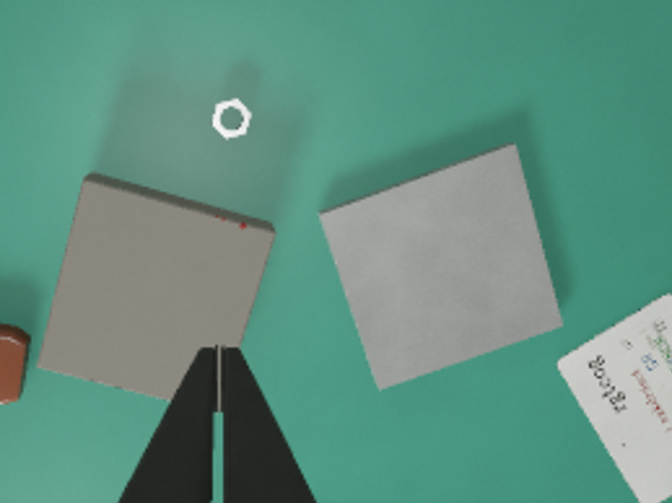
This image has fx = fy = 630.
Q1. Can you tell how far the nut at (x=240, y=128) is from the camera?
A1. 22.9 cm

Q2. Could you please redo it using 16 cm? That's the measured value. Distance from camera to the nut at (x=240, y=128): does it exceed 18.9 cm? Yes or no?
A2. no

